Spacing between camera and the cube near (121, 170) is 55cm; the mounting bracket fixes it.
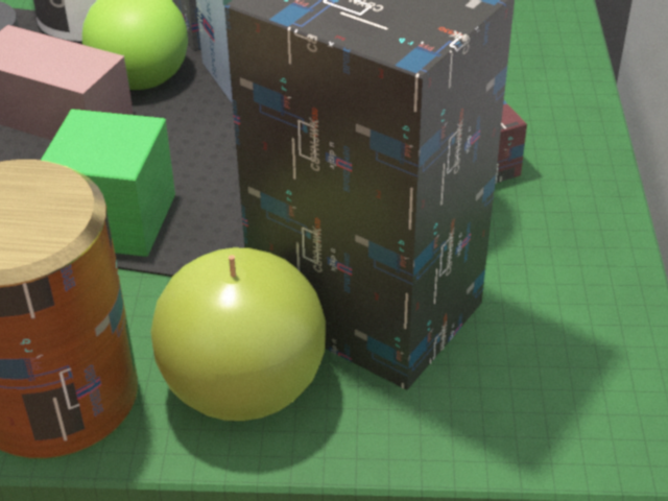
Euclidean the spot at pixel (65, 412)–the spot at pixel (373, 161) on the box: 16cm
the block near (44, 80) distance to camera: 63cm
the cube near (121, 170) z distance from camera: 55cm
